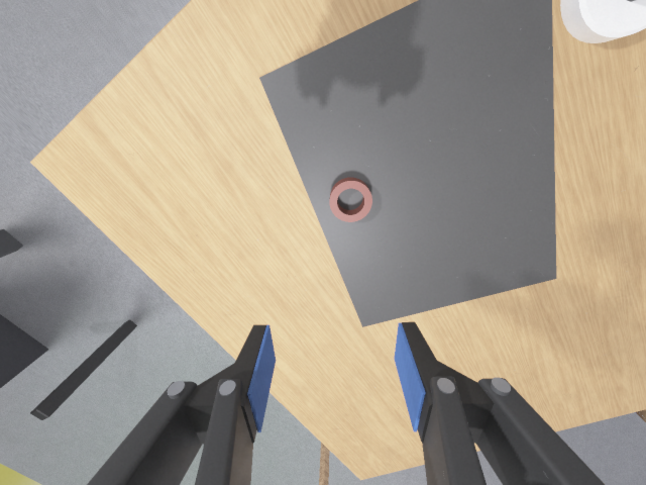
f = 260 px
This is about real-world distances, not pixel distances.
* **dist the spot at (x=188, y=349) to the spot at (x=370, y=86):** 2.026 m.
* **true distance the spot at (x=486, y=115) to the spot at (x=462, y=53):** 0.066 m.
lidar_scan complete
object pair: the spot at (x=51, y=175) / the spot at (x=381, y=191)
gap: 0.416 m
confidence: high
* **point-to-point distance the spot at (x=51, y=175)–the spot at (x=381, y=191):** 0.416 m.
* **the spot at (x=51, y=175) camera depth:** 0.329 m.
